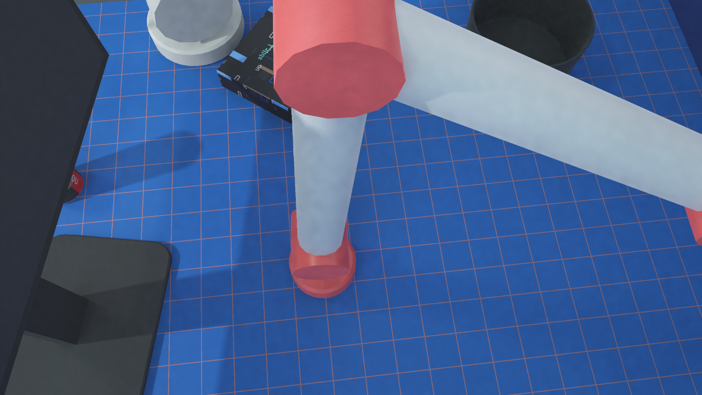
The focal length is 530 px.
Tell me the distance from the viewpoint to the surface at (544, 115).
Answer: It's roughly 29.6cm from the lens.
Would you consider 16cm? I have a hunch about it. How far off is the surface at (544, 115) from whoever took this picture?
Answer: Estimated at 29.6cm.
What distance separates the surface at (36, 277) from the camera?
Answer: I'd estimate 53.9cm.
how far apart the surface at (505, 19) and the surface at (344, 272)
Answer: Roughly 51.4cm in a straight line.
